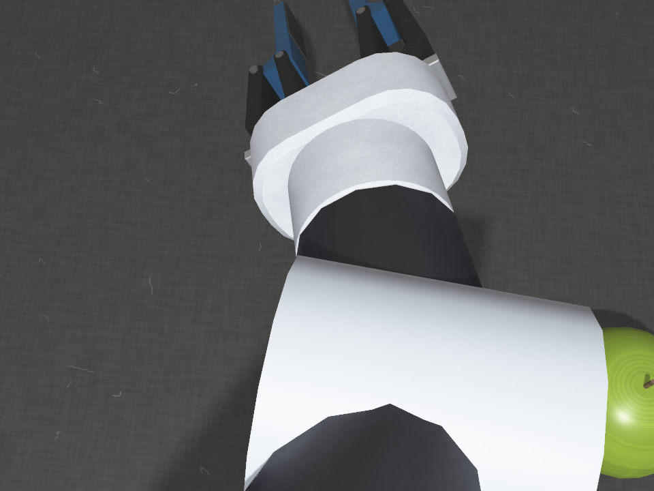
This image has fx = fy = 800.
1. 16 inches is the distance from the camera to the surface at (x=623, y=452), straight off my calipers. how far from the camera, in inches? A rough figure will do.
16 inches
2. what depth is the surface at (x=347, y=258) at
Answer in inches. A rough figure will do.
approximately 10 inches
